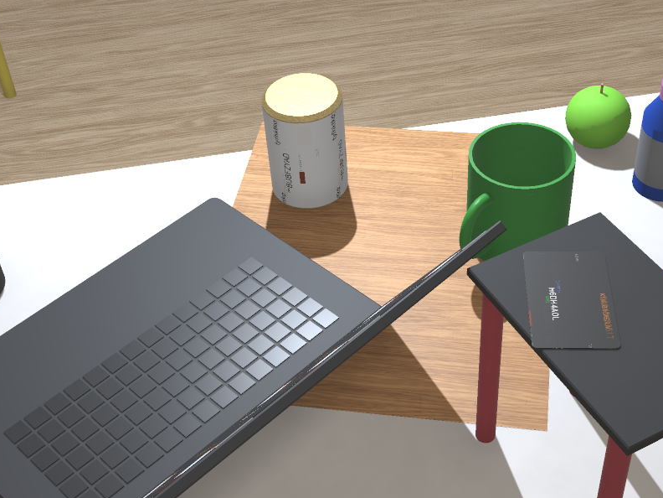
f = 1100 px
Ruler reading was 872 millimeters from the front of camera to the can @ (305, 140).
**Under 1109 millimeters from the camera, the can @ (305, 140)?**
yes

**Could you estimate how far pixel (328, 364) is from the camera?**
595 millimeters

